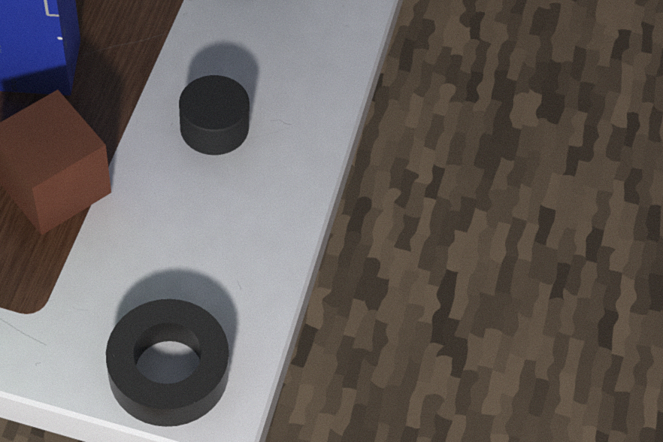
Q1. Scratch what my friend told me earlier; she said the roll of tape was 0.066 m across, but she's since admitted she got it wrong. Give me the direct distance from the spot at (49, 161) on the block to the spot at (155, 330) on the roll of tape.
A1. Just about 0.098 m.

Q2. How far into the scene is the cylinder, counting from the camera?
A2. 0.754 m.

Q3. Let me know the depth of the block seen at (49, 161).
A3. 0.711 m, roughly.

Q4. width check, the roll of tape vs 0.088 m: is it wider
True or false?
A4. false

